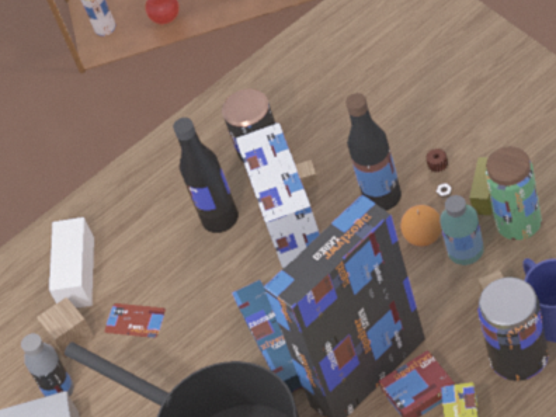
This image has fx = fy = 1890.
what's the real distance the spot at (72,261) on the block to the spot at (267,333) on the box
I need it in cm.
34
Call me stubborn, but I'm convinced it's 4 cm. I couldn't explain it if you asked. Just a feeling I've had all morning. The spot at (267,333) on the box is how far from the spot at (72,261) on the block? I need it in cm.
34
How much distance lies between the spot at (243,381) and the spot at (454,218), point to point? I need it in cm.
38
